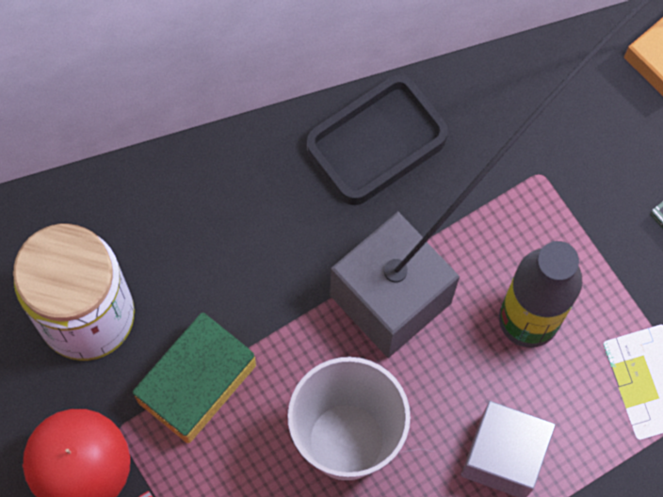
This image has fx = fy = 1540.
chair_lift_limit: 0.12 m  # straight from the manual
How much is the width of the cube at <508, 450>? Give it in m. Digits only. 0.056
